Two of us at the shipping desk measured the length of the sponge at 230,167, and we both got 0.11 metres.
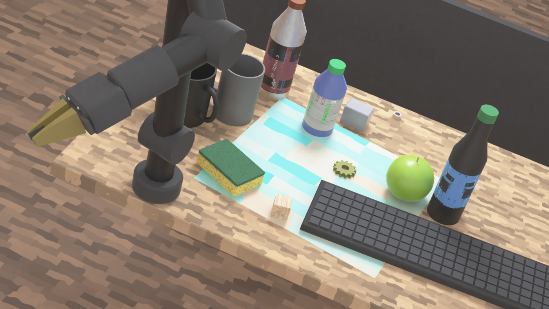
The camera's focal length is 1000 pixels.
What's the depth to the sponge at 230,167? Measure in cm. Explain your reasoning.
Actual size = 11.0 cm (your figure)
Edges: (207, 146), (253, 188)
Size in the image = √((253 - 207)² + (188 - 146)²) = 62 px
Distance from the camera = focal length × actual size / size in the image = 1000 × 11.0 / 62 = 177.4 cm
